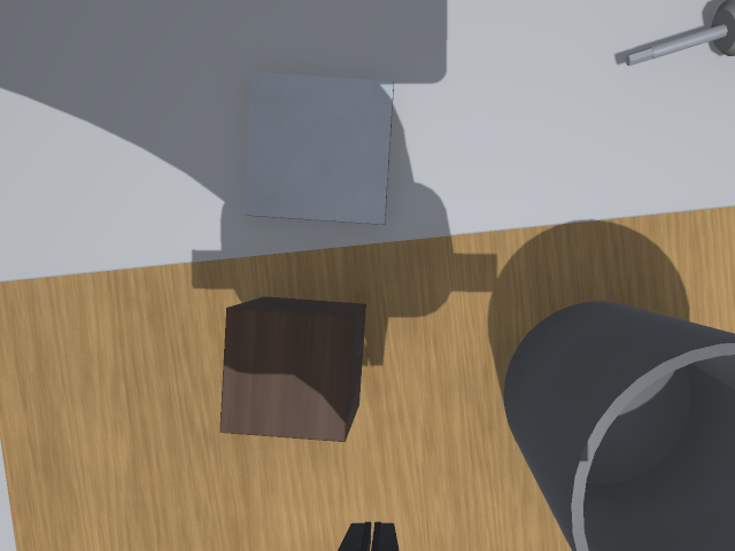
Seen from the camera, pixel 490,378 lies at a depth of 22.9cm.
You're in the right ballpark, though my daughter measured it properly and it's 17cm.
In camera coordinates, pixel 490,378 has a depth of 17cm.
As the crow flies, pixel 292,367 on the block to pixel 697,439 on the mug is 12.8cm.
